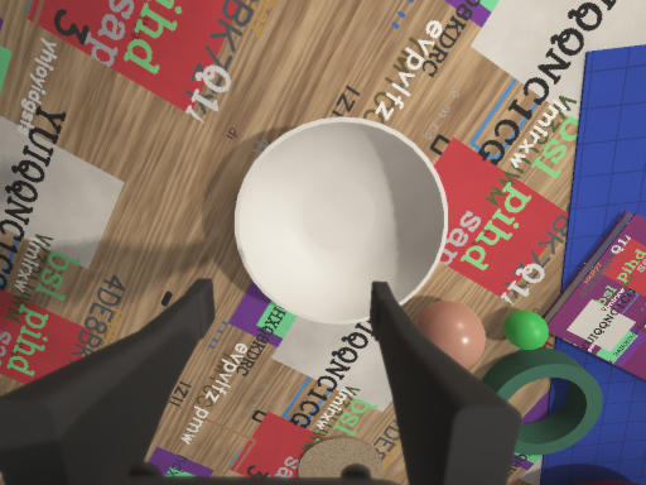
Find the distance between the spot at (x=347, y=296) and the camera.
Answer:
285 millimeters
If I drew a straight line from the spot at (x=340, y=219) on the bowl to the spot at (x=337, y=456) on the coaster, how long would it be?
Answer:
254 millimeters
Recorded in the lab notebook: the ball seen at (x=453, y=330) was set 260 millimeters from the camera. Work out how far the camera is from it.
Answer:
260 millimeters
